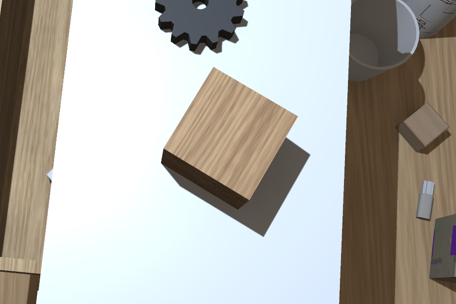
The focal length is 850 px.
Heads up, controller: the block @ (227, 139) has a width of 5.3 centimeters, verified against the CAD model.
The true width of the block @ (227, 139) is 5.3 centimeters.
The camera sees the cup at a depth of 97.9 centimeters.
